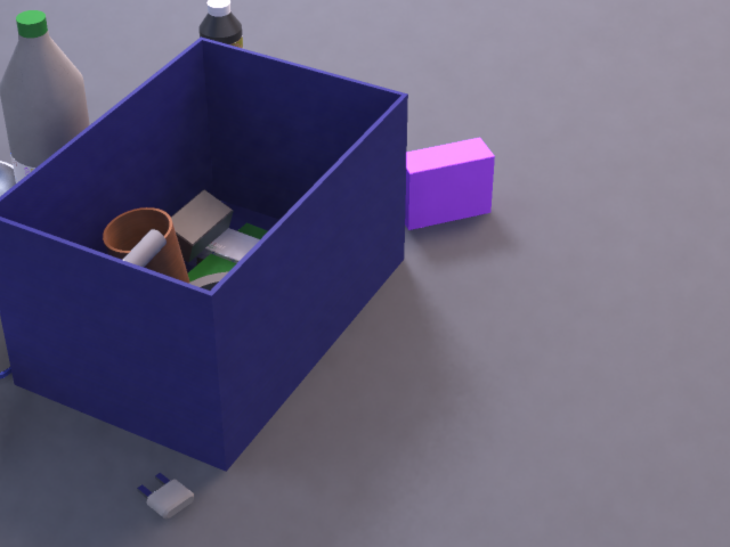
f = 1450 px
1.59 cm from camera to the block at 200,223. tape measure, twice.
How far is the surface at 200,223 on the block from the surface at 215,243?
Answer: Roughly 0.04 m in a straight line.
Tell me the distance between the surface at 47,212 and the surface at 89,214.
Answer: Somewhere around 0.08 m.
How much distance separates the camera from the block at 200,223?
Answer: That 1.59 cm doesn't fit this picture. I'd estimate 1.59 m.
